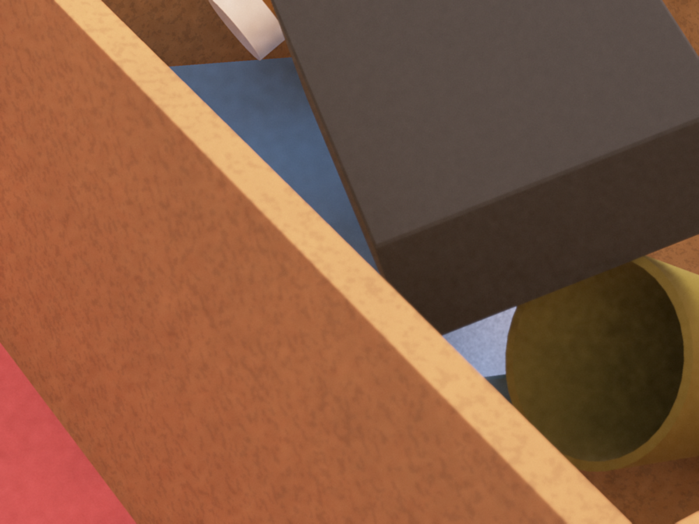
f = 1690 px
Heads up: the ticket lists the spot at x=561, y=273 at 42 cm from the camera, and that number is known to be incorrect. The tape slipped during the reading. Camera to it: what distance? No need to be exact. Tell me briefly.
50 cm, roughly.

